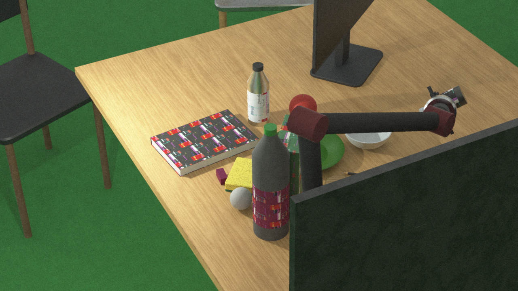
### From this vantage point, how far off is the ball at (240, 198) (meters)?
2.36 m

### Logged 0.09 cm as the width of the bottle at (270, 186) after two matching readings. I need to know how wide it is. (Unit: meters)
About 0.09 m, going by the photo. Is 0.09 cm a typo?

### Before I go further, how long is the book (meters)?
0.25 m

